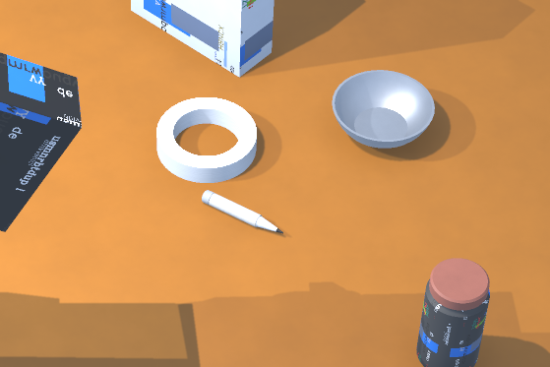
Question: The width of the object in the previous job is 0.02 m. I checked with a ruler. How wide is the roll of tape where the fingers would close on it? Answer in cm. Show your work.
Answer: Depth ≈ 198.4 cm
Opposite edges: (156, 140), (256, 140)
Size in pixels = 256 − 156 = 100 px
Focal length ≈ 1770 px
Actual size = depth × size in pixels ÷ focal length = 198.4 × 100 ÷ 1770 = 11.2 cm
